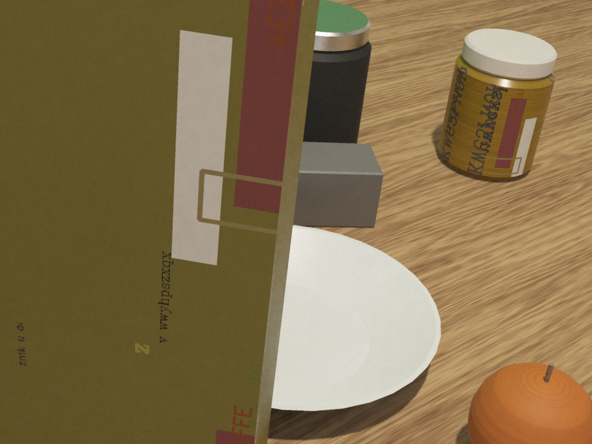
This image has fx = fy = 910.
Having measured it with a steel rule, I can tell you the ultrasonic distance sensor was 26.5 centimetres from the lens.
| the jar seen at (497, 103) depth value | 68.2 centimetres |
